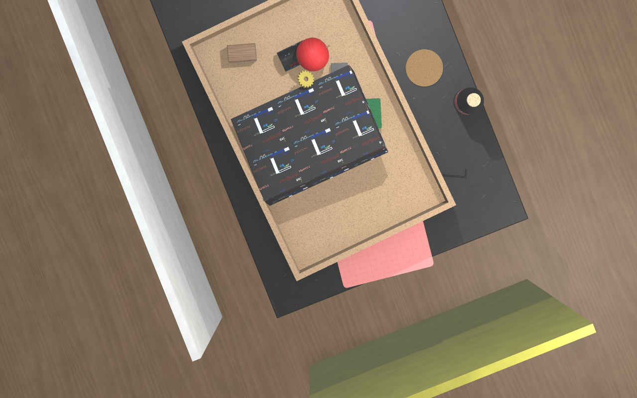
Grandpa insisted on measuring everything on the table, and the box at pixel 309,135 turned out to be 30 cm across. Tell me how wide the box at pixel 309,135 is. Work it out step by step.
Physical size ≈ 30.0 cm (as stated)
No estimate is needed, so the answer is 30.0 cm.
